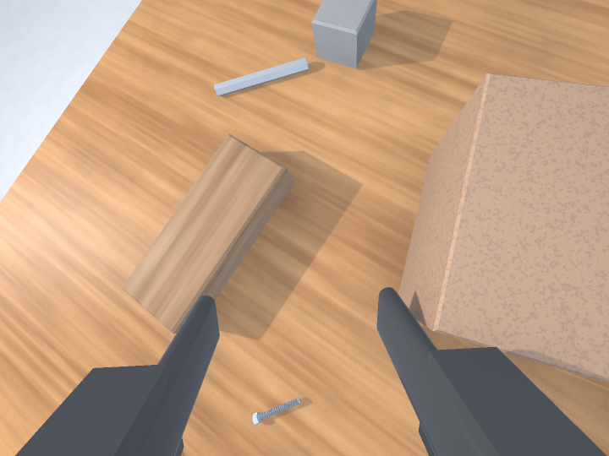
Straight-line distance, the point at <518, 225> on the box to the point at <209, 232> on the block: 124 mm.
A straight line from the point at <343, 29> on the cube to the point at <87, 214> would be 194 mm long.
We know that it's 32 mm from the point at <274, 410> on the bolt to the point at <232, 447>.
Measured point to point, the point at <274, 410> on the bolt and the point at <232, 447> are 32 mm apart.
